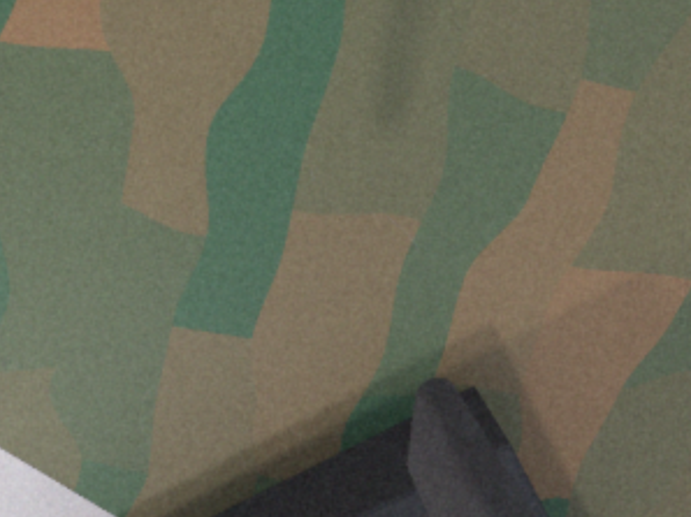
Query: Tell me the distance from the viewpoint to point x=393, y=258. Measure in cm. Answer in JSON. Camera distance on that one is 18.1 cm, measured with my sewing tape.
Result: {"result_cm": 18.1}
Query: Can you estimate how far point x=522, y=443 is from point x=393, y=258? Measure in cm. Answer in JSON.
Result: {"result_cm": 6}
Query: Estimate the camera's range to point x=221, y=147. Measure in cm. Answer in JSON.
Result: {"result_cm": 16.5}
